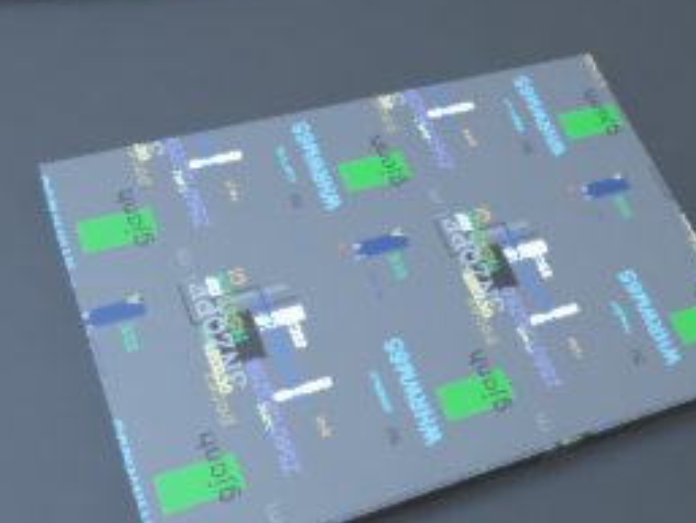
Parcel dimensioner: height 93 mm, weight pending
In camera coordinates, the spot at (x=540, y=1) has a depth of 462 mm.
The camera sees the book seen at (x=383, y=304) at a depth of 355 mm.
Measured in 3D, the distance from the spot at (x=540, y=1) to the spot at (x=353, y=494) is 254 mm.
